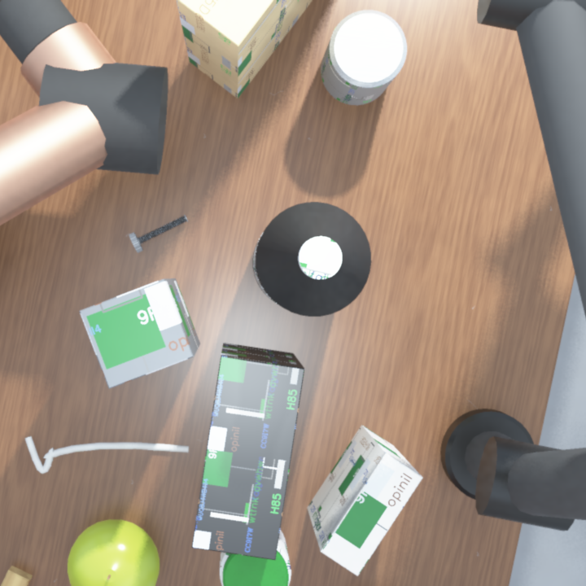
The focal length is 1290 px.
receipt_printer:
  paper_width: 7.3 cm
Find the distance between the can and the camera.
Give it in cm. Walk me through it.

Actual span ≈ 6.4 cm
Edge pixels: (328, 44), (398, 72)
Apparent span = √((398 - 328)² + (72 - 44)²) = 75 px
Depth = focal length · actual span / apparent span = 1290 · 6.4 / 75 = 110.1 cm
